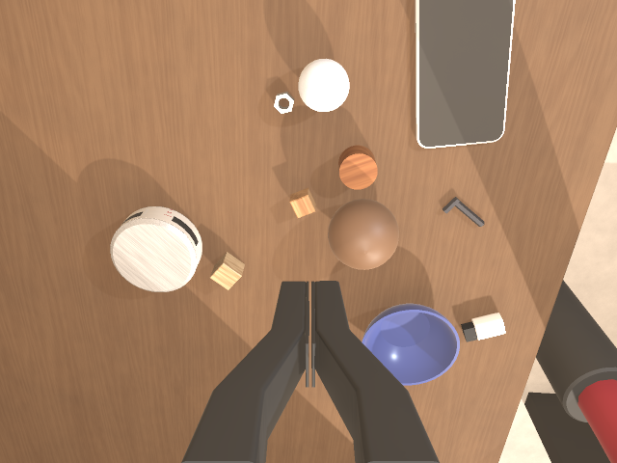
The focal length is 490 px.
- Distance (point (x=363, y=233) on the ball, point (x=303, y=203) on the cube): 0.071 m
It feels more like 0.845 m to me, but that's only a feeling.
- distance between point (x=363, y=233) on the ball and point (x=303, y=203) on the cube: 0.071 m
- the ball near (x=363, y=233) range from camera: 0.424 m
